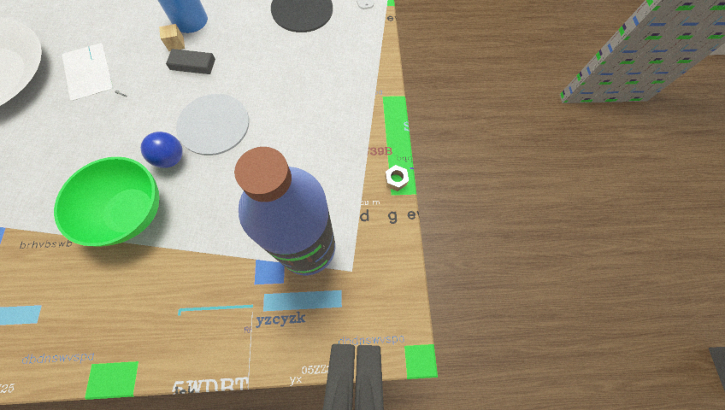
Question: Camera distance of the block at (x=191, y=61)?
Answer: The depth at the block at (x=191, y=61) is 17.4 inches.

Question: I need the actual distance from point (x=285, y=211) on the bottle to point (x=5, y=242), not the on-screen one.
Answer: The distance from point (x=285, y=211) on the bottle to point (x=5, y=242) is 15.3 inches.

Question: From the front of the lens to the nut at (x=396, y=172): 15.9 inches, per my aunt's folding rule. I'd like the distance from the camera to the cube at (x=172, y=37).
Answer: The cube at (x=172, y=37) has a depth from the camera of 17.6 inches.

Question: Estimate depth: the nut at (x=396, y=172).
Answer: The depth at the nut at (x=396, y=172) is 15.9 inches.

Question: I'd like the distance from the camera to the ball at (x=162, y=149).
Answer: Along the camera's viewing axis, the ball at (x=162, y=149) is 14.6 inches out.

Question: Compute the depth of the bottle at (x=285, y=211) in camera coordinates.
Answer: Measured from the camera, the bottle at (x=285, y=211) is 8.2 inches away.

